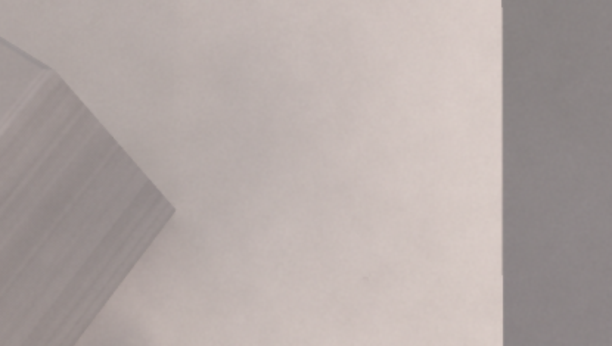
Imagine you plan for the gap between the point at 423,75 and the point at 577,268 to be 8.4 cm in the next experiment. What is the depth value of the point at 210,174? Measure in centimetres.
It's about 19.1 centimeters away.
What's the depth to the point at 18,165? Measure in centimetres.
About 13.3 centimeters.
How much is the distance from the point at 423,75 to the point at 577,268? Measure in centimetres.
Approximately 5.5 centimeters.
